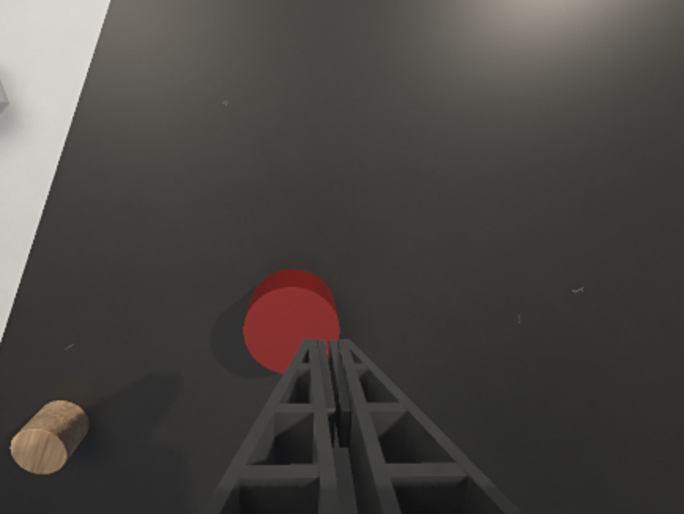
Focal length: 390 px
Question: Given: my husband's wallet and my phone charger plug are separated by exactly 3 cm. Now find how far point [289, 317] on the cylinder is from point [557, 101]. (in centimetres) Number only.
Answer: 16

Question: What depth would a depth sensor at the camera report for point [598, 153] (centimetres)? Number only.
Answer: 20

